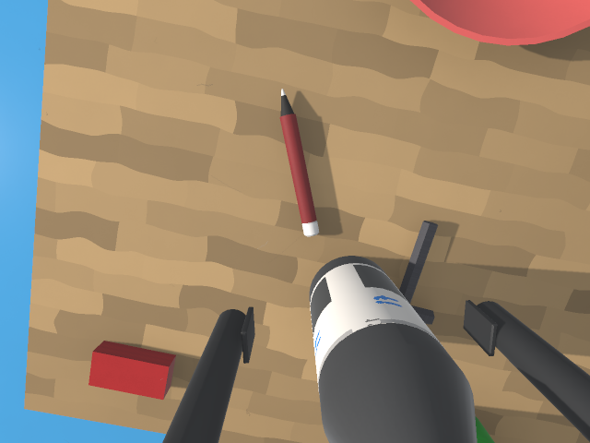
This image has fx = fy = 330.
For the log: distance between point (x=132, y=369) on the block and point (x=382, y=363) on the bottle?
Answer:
Roughly 17.4 centimeters.
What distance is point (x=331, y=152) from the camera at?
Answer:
Somewhere near 19.5 centimeters.
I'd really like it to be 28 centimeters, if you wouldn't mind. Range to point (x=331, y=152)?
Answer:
That's 19.5 centimeters.
